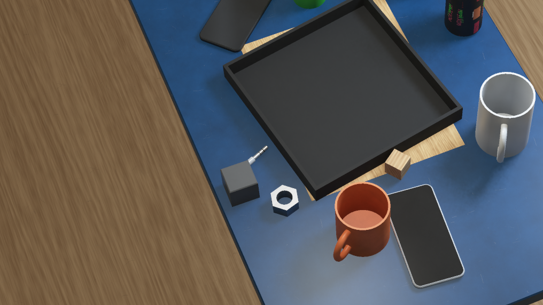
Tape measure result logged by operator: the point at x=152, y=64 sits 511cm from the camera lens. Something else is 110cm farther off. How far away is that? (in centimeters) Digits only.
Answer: 621
